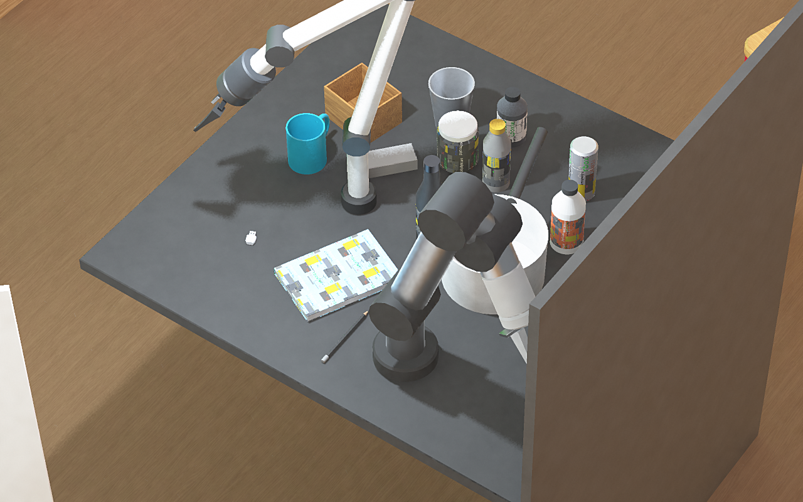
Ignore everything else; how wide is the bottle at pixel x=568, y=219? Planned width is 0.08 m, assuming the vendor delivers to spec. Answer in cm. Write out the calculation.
Distance from the camera ≈ 440.2 cm
Opposite edges: (551, 215), (584, 217)
Size in the image = √((584 − 551)² + (217 − 215)²) = 33 px
Focal length ≈ 2360 px
Actual size = distance from the camera × size in the image ÷ focal length = 440.2 × 33 ÷ 2360 = 6.2 cm
